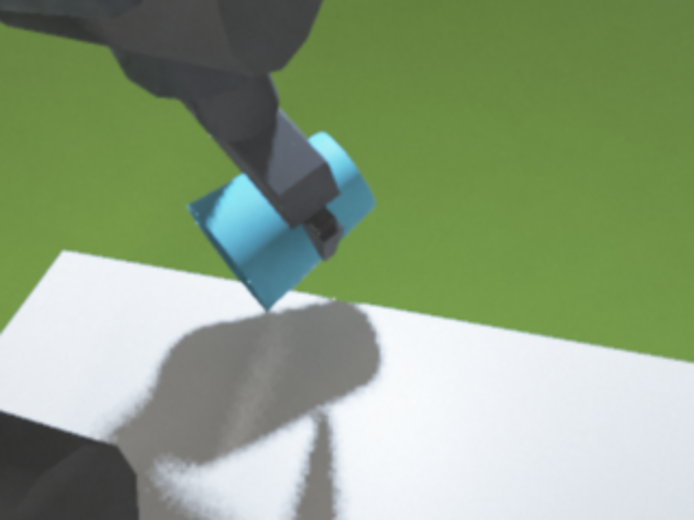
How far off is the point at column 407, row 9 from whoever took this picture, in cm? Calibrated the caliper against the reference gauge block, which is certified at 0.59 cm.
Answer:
roughly 221.3 cm
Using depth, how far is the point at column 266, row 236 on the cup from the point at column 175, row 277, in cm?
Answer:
roughly 13.1 cm
